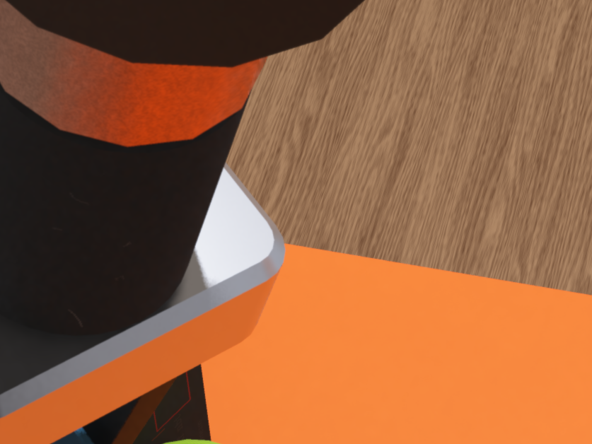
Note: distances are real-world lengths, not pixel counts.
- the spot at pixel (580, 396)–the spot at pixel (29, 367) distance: 41.2 cm
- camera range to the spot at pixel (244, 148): 213.7 cm
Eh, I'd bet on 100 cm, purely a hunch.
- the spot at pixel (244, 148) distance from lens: 213.7 cm
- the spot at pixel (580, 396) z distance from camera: 79 cm
